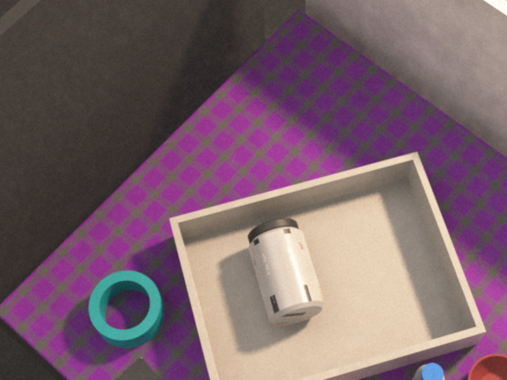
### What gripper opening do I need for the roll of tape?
0.11 m.

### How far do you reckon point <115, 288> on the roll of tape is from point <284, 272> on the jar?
0.27 m.

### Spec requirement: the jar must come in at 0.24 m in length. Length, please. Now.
0.16 m.

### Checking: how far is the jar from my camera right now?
1.41 m.

